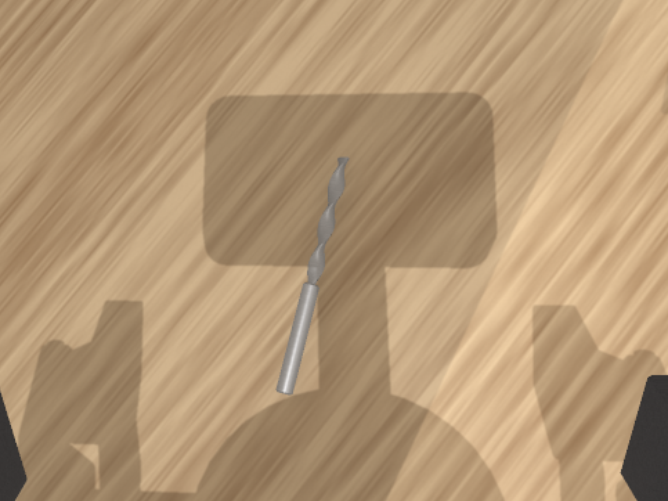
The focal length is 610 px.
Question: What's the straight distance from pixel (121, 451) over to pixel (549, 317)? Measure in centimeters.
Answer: 11.8

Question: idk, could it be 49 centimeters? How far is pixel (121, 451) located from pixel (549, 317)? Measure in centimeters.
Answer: 11.8

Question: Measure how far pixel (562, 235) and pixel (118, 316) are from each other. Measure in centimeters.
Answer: 12.2

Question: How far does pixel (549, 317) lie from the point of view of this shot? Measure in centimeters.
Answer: 15.8

